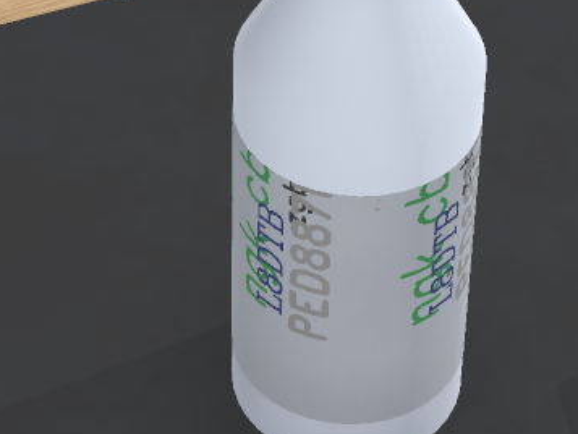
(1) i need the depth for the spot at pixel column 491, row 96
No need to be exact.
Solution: 88 cm.
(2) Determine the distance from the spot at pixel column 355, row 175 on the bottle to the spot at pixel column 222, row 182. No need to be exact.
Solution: Close to 15 cm.
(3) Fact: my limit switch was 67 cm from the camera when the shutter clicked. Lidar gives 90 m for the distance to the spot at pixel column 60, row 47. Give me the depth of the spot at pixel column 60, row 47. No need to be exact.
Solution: 90 m can't be right. It looks like about 90 cm.
